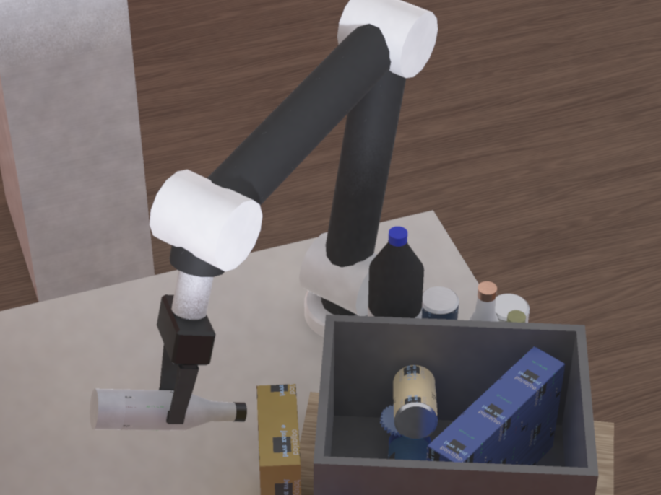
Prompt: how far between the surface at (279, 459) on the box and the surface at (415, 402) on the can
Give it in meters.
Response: Approximately 0.25 metres

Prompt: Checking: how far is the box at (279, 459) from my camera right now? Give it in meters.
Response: Approximately 2.22 metres

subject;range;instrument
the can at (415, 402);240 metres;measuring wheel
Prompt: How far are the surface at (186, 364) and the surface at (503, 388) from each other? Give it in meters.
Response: Approximately 0.48 metres

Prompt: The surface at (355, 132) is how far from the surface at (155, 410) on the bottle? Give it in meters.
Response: Approximately 0.56 metres

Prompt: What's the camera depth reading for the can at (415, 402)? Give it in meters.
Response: 240 metres can't be right. It looks like about 2.35 metres.

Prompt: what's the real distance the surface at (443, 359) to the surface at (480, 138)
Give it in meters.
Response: Approximately 1.72 metres

